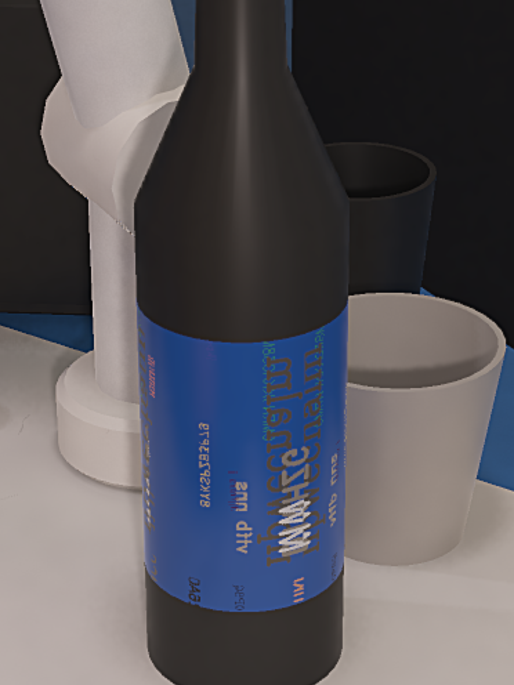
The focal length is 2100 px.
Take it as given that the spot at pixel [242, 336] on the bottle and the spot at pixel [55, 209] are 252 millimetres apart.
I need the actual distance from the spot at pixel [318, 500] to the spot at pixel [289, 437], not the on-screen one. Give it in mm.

Straight line: 26 millimetres.

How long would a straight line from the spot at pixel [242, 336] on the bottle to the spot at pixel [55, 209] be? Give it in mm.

It comes to 252 millimetres.

